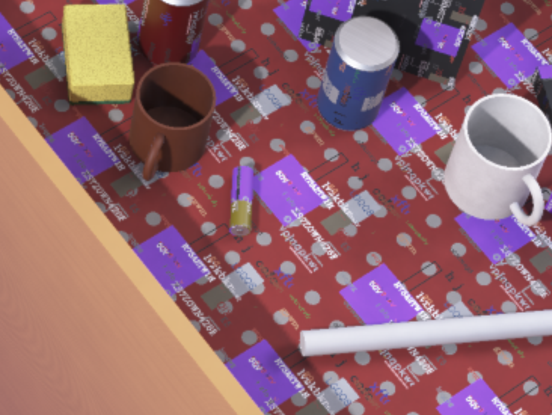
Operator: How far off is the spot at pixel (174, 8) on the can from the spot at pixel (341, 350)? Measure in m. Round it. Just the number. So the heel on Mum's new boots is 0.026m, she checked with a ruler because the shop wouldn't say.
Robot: 0.4
